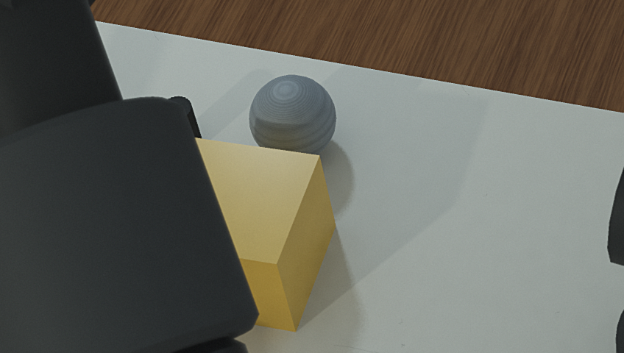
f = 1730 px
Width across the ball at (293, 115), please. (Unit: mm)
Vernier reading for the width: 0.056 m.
56
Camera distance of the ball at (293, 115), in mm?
1098
